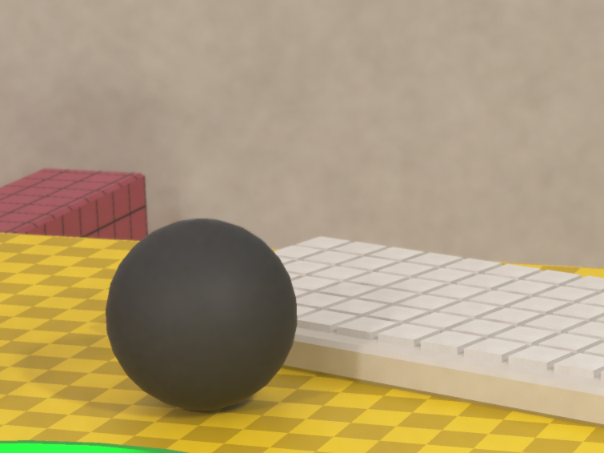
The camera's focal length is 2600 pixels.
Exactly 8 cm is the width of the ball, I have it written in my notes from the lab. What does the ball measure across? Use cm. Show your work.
Physical span ≈ 8.0 cm (your figure)
Answer: 8.0 cm
